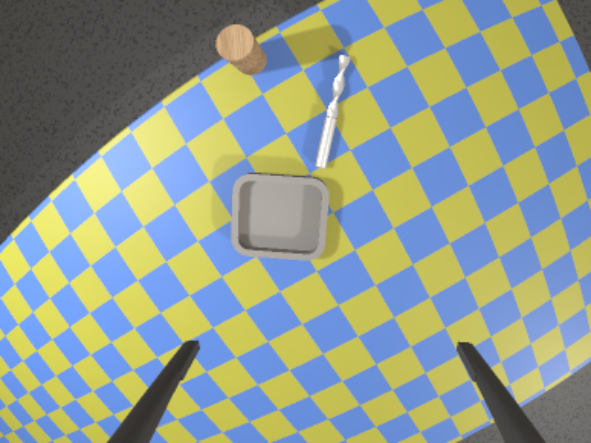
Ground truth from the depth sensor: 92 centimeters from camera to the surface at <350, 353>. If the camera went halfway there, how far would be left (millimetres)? 460 mm
